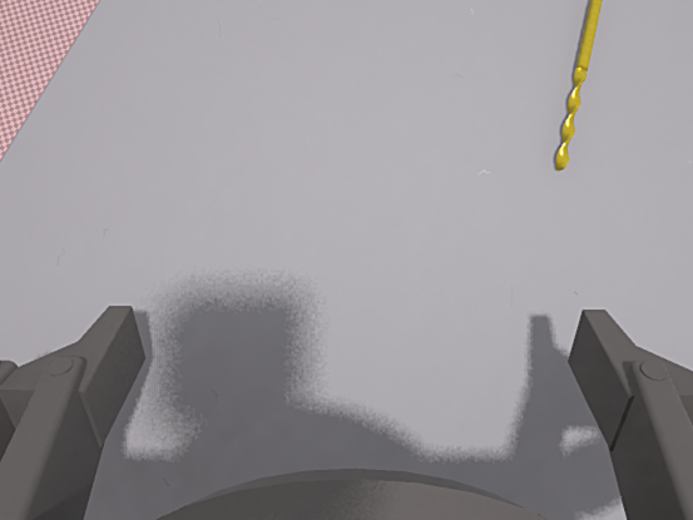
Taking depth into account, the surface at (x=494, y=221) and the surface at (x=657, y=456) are 8.1 cm apart.
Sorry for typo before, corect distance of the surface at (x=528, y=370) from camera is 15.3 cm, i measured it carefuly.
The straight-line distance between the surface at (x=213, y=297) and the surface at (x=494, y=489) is 9.4 cm.
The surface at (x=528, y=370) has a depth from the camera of 15.3 cm.
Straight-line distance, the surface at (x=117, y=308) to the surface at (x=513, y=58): 13.8 cm.
